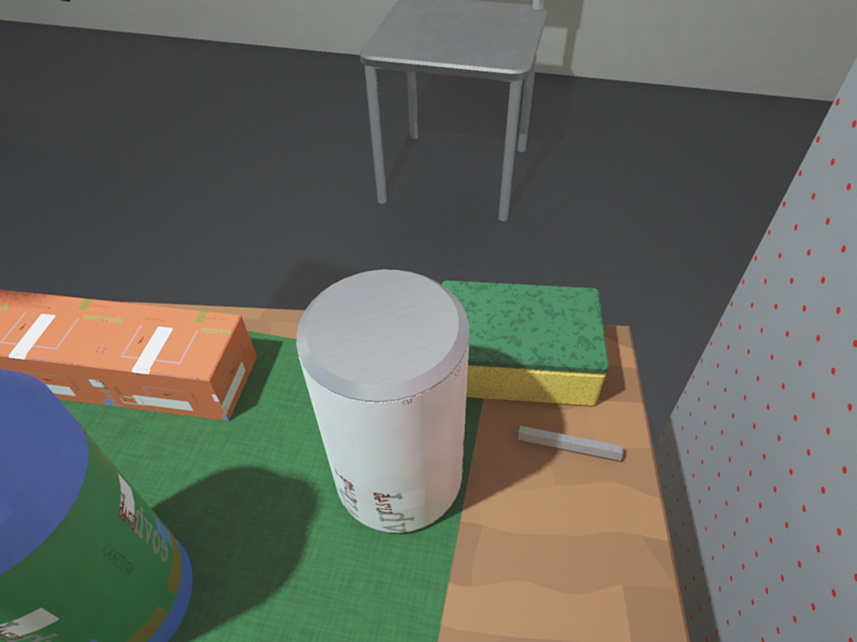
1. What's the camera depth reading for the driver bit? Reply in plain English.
About 32 centimetres from the camera.
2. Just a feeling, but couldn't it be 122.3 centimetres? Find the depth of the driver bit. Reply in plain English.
Its depth is about 32 centimetres.
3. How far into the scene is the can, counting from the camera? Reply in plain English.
The camera is 20.7 centimetres from the can.
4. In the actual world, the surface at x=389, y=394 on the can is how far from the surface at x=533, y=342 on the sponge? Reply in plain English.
They're about 14.1 centimetres apart.
